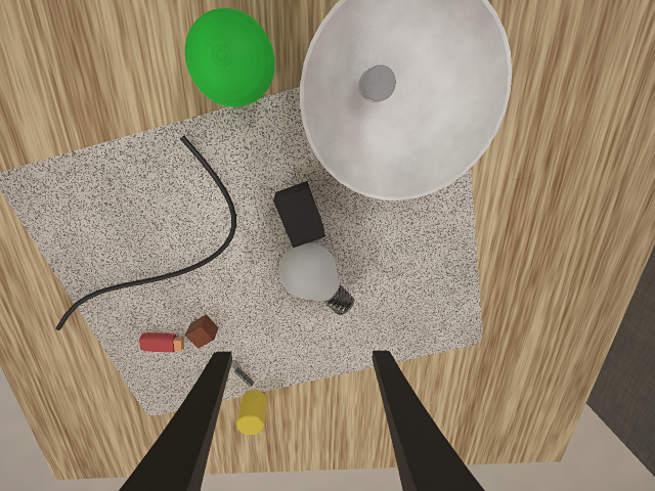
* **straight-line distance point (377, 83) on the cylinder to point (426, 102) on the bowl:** 5.8 centimeters
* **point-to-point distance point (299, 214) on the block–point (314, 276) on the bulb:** 6 centimeters
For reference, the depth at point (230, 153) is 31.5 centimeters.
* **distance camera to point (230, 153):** 31.5 centimeters
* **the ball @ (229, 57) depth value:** 22.7 centimeters
